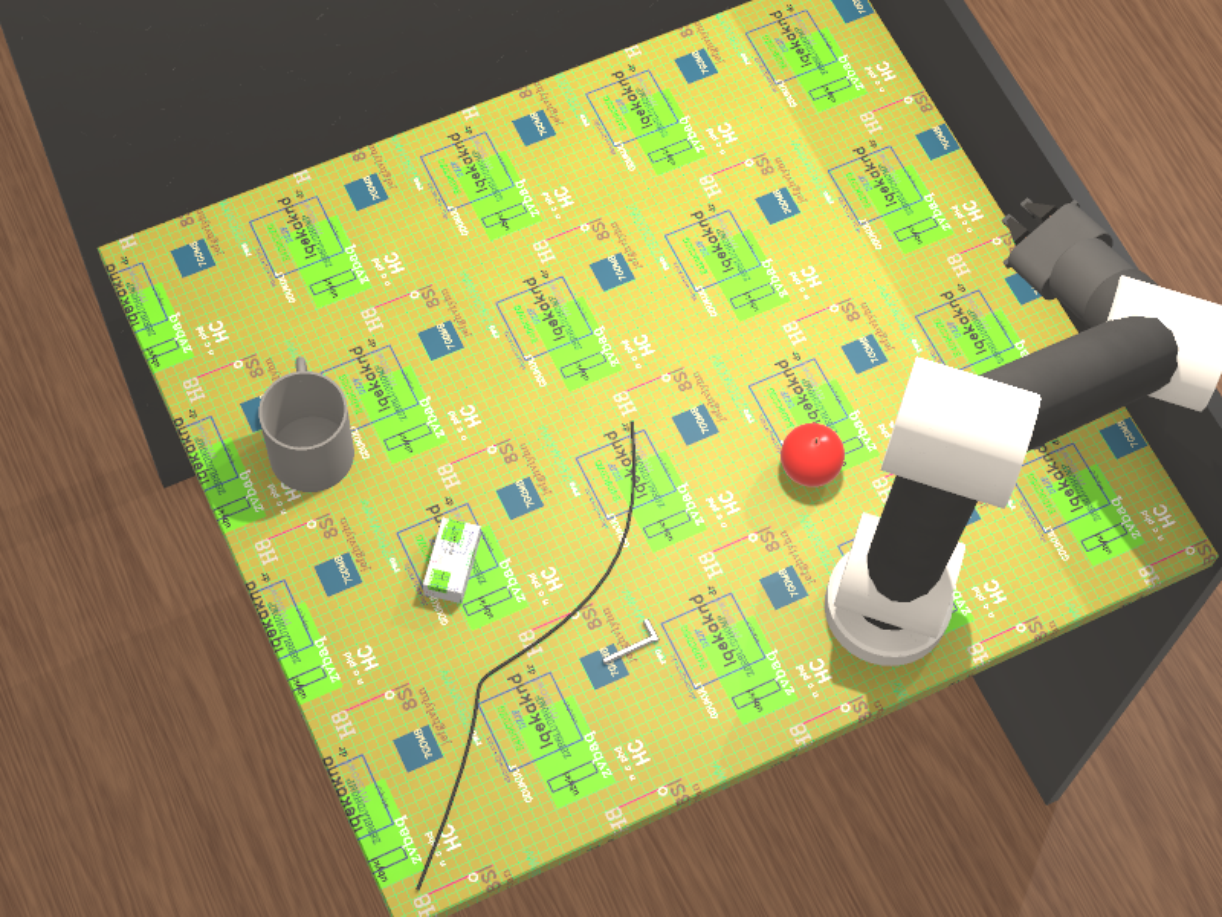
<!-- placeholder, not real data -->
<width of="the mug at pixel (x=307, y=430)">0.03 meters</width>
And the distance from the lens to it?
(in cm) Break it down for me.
Actual span ≈ 9.3 cm
Edges: (263, 434), (348, 415)
Span in pixels = √((348 - 263)² + (434 - 415)²) = 87 px
Focal length ≈ 2270 px
Depth = focal length · actual span / span in pixels = 2270 · 9.3 / 87 = 242.7 cm
